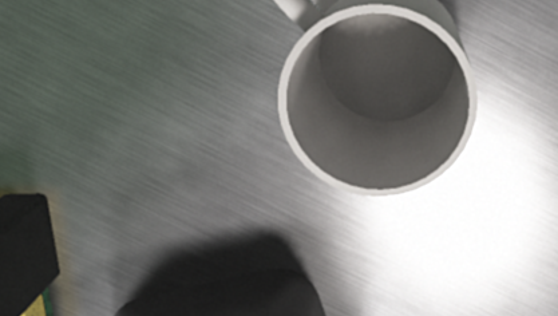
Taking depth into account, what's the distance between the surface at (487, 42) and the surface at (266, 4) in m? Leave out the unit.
0.11
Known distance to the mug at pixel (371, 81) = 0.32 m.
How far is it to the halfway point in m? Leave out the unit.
0.16
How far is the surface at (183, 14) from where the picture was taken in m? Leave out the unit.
0.33
